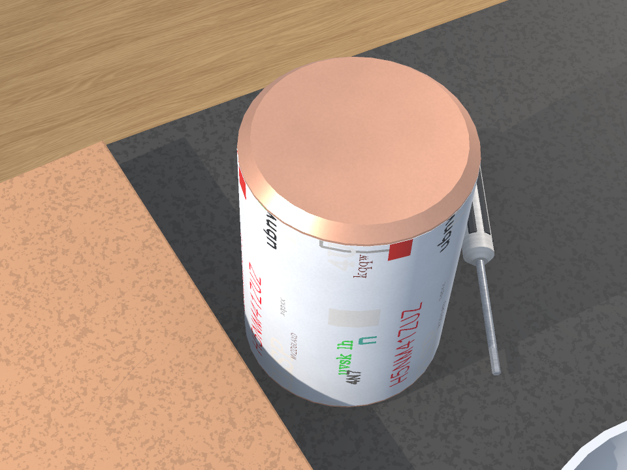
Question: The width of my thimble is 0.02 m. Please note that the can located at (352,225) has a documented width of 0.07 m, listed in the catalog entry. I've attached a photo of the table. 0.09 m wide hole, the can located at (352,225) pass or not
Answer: yep

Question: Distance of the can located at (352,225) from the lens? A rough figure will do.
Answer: about 0.32 m

